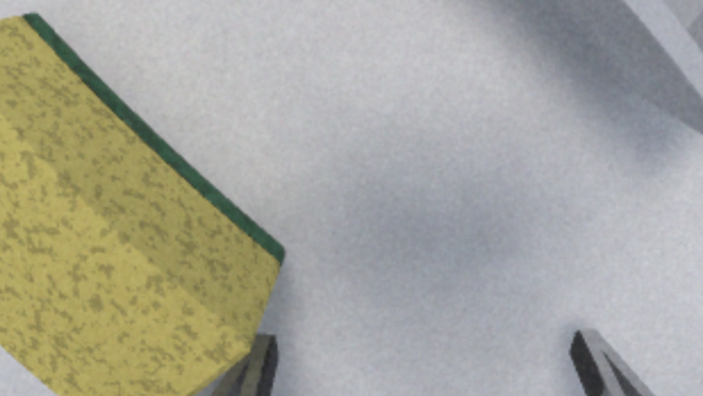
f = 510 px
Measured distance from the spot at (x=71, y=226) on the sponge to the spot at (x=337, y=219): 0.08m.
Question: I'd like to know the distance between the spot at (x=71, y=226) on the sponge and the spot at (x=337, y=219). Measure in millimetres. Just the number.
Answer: 80

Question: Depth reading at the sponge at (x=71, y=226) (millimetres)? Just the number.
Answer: 112

